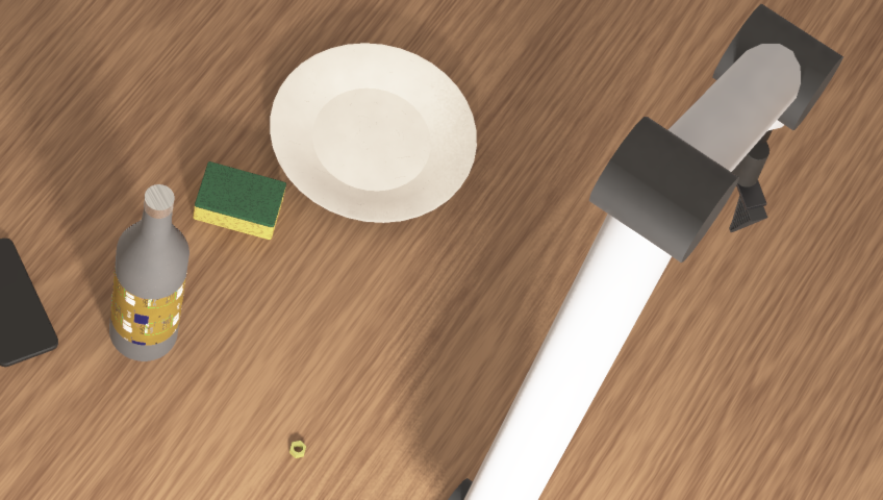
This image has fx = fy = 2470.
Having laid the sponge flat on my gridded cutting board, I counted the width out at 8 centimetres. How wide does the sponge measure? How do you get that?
Physical size = 8.0 cm (as stated)
So the width is 8.0 cm.
